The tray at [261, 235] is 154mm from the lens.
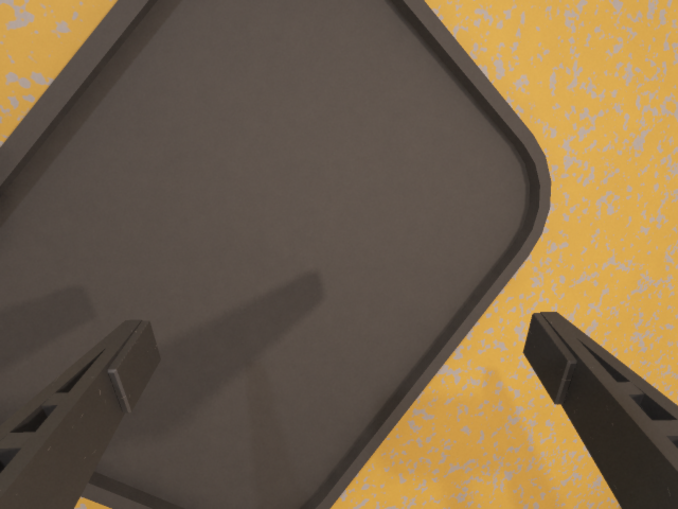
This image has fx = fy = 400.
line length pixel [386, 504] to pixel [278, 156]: 178mm
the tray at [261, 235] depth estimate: 154mm
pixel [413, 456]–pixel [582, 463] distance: 117mm
